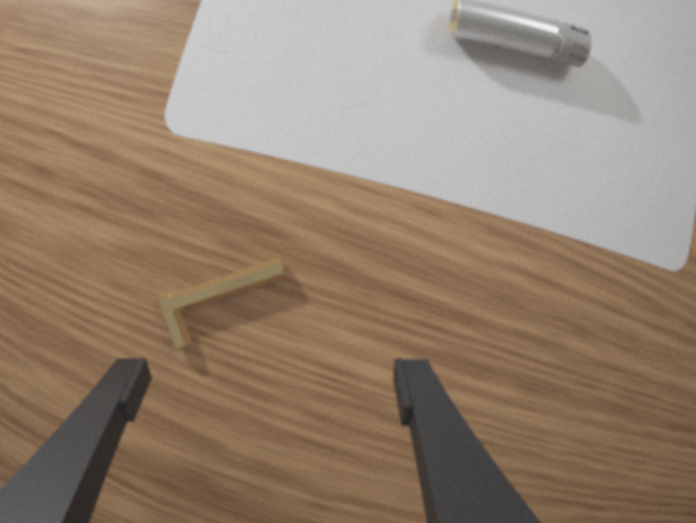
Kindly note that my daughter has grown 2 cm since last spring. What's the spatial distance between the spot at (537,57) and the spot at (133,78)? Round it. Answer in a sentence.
Measured in 3D, the distance from the spot at (537,57) to the spot at (133,78) is 21 cm.

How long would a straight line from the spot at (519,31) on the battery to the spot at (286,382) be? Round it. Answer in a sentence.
From the spot at (519,31) on the battery to the spot at (286,382) it is 20 cm.

